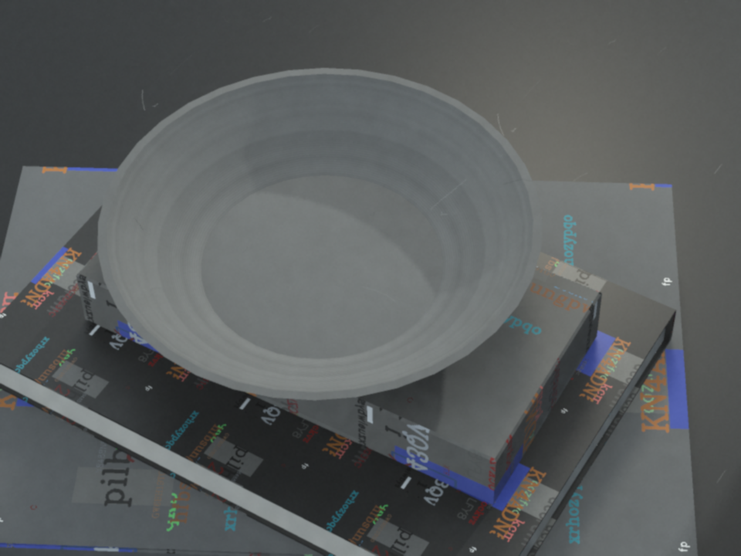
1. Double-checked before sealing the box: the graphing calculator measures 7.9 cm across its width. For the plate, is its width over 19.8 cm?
no
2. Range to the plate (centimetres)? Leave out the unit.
63.3
